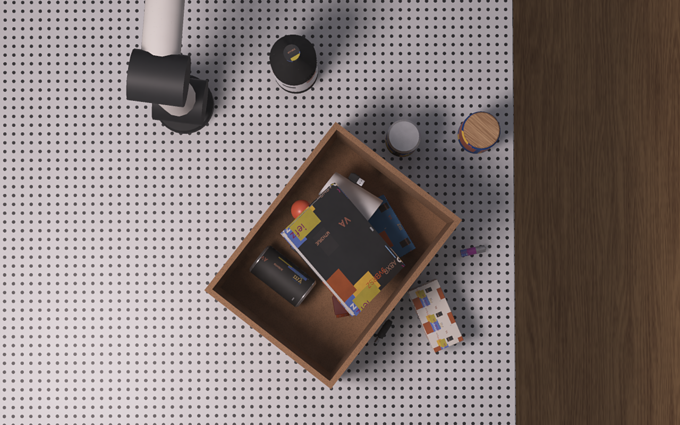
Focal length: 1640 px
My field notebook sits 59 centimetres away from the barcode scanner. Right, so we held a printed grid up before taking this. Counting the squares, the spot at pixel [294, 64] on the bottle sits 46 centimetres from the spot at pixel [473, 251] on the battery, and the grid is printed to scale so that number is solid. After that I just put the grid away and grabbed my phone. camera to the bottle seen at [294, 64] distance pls The depth is 249 centimetres.
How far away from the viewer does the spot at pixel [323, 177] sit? The camera is 271 centimetres from the spot at pixel [323, 177].
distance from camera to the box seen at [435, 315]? 264 centimetres from the camera.
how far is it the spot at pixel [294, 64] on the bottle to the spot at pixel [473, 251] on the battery I get 46 centimetres.
